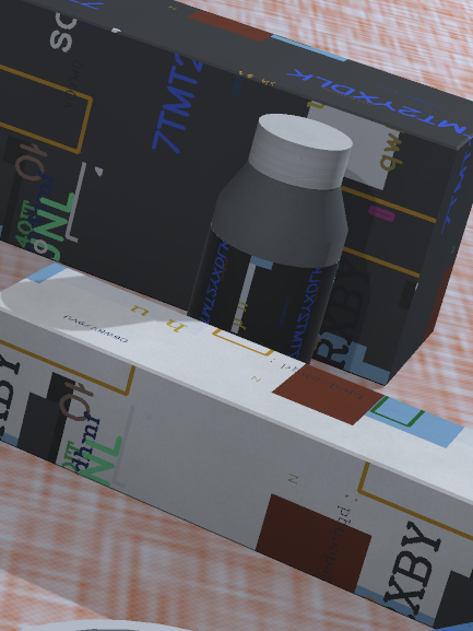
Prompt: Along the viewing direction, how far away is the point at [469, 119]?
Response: 73.2 cm

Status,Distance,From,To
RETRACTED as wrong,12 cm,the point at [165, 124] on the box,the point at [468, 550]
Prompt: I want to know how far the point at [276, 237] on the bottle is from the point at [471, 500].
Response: 12.1 cm

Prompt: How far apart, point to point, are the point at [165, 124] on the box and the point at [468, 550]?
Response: 21.8 cm

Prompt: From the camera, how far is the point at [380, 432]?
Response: 59.5 cm

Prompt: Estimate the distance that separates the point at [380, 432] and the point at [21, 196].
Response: 21.1 cm

